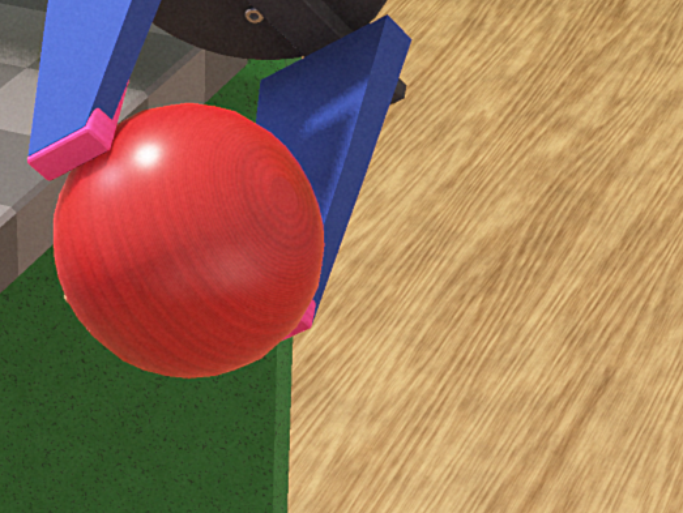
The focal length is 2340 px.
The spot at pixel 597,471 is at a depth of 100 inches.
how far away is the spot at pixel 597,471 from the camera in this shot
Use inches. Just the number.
100
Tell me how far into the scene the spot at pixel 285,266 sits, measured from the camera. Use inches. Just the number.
23.6
